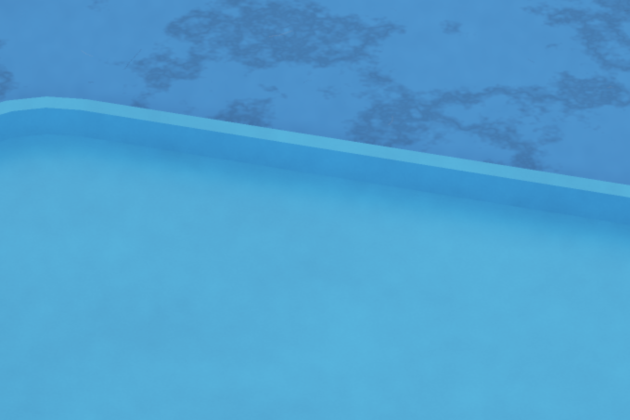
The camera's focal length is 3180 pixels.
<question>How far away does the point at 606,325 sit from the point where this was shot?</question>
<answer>Close to 103.3 cm.</answer>
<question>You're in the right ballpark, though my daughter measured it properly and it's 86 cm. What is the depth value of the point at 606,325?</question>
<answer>86 cm.</answer>
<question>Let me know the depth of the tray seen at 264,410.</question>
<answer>82.8 cm.</answer>
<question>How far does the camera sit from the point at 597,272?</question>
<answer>It's 88 cm away.</answer>
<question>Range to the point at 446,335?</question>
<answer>The camera is 85.6 cm from the point at 446,335.</answer>
